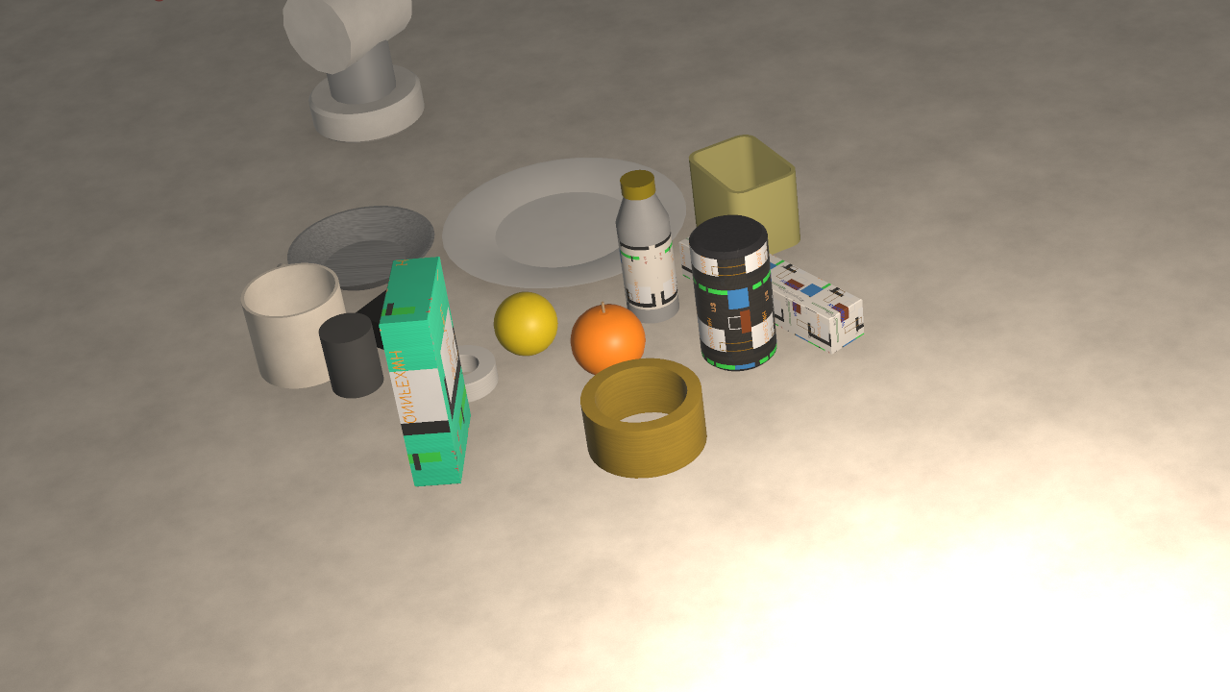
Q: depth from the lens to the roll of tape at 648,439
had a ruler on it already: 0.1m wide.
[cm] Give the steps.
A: True span ≈ 10.0 cm (from the question)
Edge pixels: (584, 425), (703, 410)
Span in pixels = √((703 − 584)² + (425 − 410)²) = 120 px
Focal length ≈ 2030 px
Distance from the camera = focal length × true span ÷ span in pixels = 2030 × 10.0 ÷ 120 = 169.2 cm
